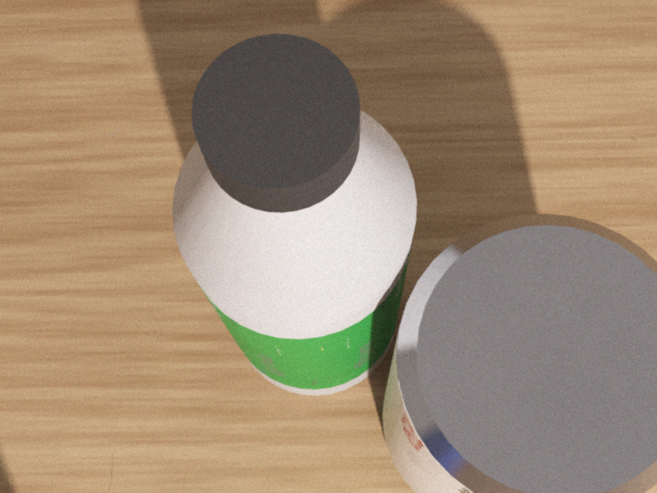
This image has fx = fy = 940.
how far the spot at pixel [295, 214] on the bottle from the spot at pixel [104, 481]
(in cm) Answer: about 17.1 cm
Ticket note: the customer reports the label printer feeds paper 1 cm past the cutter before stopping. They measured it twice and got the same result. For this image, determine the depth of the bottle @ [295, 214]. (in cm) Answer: about 18 cm
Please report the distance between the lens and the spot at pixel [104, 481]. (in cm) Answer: about 31.2 cm
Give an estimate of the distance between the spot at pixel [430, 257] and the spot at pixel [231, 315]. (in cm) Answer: about 12.7 cm
